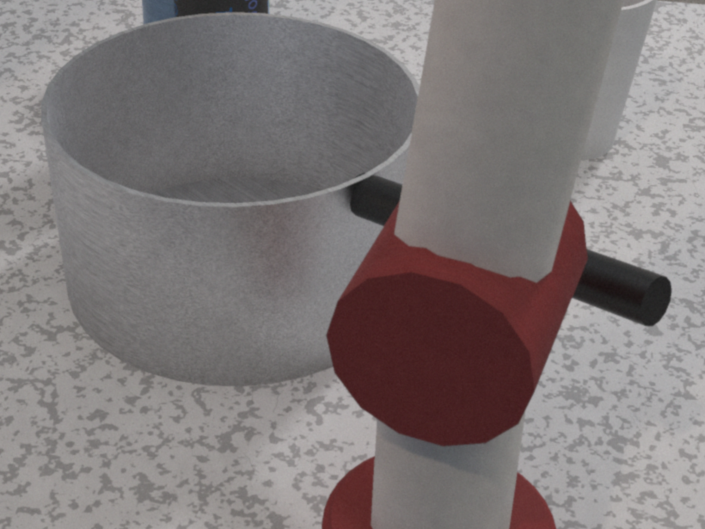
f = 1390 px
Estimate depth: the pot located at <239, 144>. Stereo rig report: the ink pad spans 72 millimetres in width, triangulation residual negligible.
857 millimetres or so.
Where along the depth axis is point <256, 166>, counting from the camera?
I'd say 865 millimetres.
